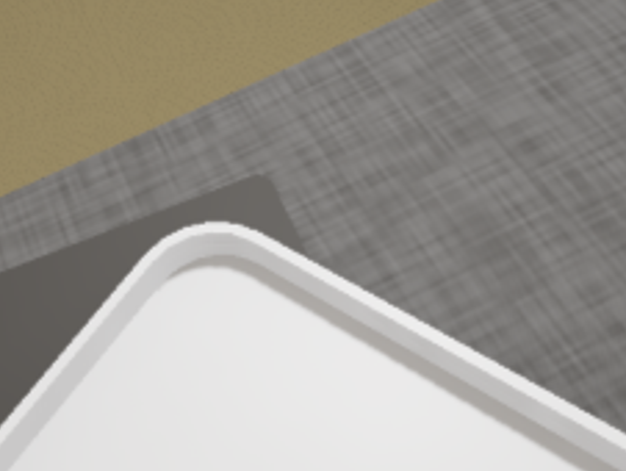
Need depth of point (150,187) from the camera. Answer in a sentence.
That's 48.6 centimetres.
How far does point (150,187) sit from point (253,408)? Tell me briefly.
approx 16 centimetres
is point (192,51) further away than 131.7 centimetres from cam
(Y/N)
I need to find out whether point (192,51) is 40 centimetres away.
Y
